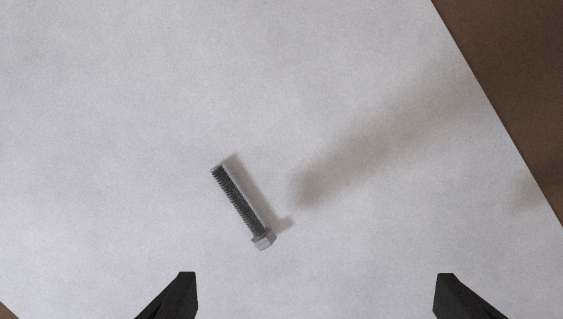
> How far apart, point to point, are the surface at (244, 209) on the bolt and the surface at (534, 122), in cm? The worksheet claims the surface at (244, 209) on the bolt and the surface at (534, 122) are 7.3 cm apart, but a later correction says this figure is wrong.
12.5
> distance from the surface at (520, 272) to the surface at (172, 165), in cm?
16.4
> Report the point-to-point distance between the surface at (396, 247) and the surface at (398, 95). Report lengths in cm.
6.8
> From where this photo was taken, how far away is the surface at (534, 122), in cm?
13.4
